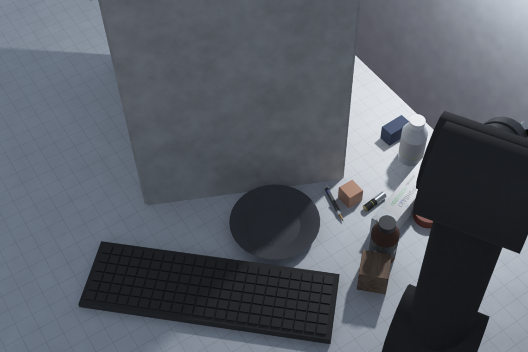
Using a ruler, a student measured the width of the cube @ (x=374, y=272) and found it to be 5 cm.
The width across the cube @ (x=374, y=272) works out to 5 cm.
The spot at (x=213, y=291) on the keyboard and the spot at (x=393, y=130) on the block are 48 cm apart.
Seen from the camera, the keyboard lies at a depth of 134 cm.
